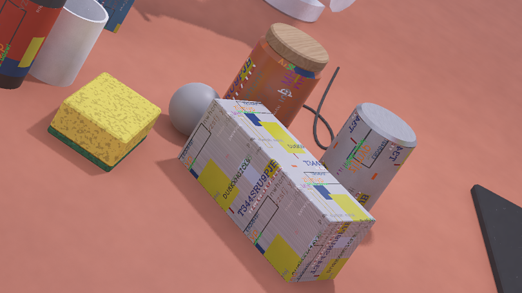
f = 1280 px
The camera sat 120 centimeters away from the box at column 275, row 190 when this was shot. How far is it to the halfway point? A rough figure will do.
60 centimeters.
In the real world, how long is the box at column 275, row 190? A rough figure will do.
Approx. 20 centimeters.
